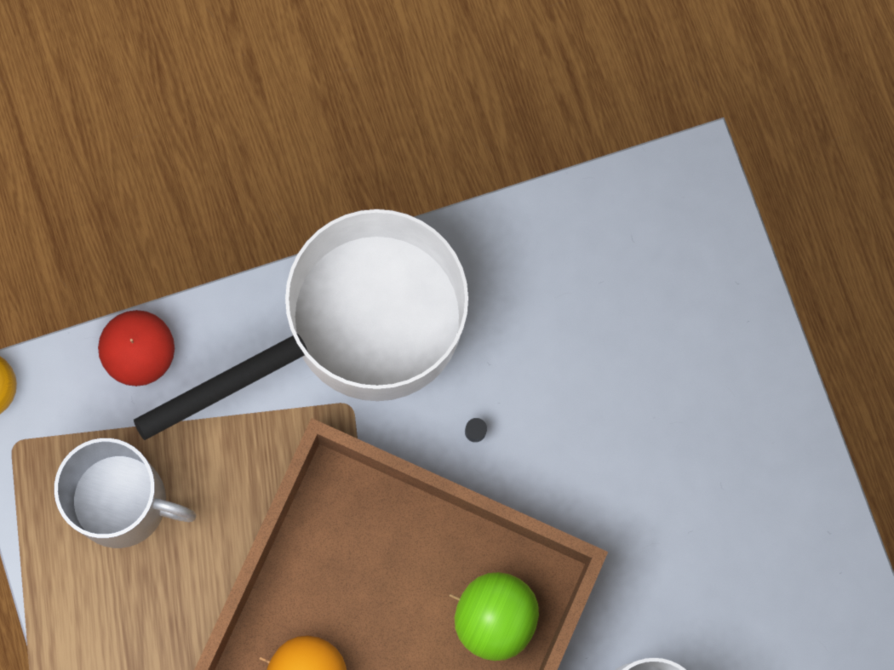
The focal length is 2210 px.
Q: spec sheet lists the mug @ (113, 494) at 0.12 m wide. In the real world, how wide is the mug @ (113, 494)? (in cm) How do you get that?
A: True size ≈ 12.0 cm (as stated)
Answer: 12.0 cm
